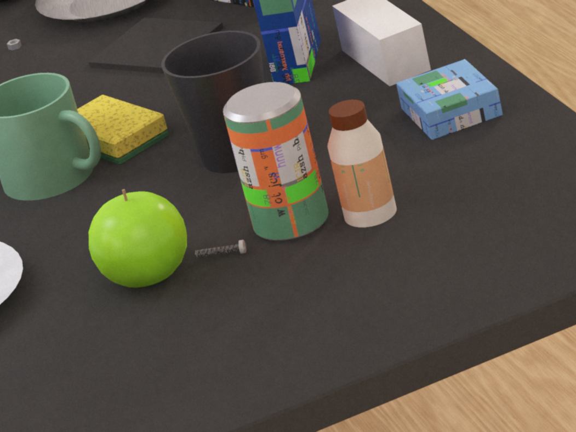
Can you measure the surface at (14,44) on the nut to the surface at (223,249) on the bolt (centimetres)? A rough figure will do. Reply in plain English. I get 58 centimetres.
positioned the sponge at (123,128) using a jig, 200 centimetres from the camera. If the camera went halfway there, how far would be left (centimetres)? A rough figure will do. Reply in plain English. Going by the figure you gave, it's 100 centimetres.
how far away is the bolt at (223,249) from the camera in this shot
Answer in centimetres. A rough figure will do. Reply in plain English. That's 179 centimetres.
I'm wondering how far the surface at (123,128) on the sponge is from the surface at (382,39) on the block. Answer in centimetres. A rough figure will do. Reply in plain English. It comes to 26 centimetres.
